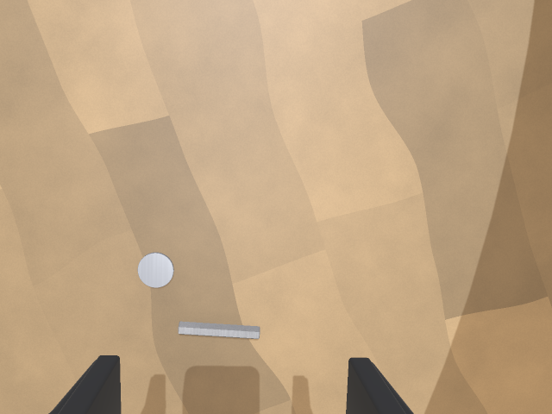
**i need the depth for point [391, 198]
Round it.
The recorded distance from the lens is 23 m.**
About 23 cm, going by the photo. Is 23 m a typo?

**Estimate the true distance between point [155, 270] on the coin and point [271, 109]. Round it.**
About 12 cm, straight-line.

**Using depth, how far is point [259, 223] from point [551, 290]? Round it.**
Estimated: 18 cm.

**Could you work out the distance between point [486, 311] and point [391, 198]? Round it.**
Close to 9 cm.

